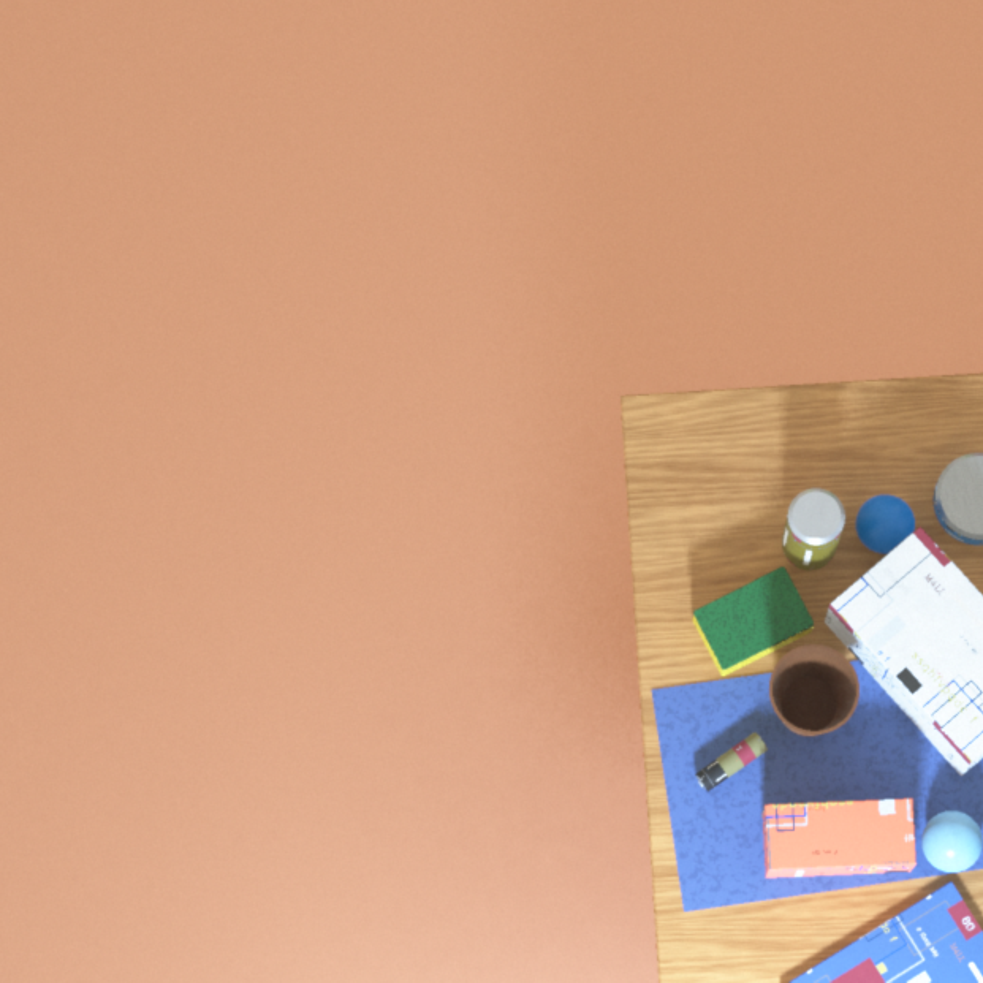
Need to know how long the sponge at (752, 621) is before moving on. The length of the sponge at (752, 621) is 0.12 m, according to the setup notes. 0.12 m.
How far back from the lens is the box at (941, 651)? 3.85 m.
